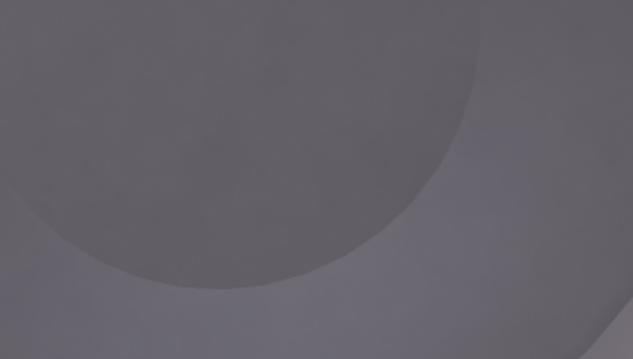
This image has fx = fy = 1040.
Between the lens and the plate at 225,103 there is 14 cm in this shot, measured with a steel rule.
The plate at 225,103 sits 14 cm from the camera.
